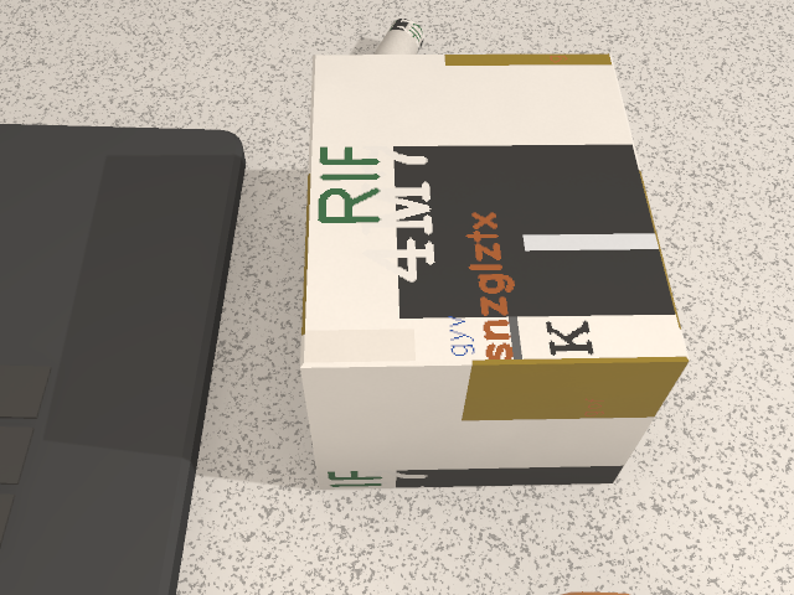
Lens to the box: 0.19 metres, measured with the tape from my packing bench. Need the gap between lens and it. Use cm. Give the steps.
Distance from the camera = 19.0 cm (from the question)
No estimate is needed, so the answer is 19.0 cm.
